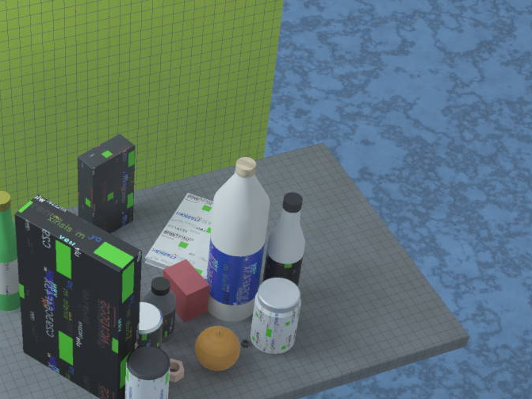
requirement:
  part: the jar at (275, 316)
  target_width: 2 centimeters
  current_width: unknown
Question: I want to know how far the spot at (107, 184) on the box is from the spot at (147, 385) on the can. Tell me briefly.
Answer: Somewhere around 43 centimeters.

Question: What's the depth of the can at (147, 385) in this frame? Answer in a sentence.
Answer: Its depth is about 195 centimeters.

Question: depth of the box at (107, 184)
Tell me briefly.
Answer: Approximately 222 centimeters.

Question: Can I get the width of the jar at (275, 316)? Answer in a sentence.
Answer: I'd estimate 7 centimeters.

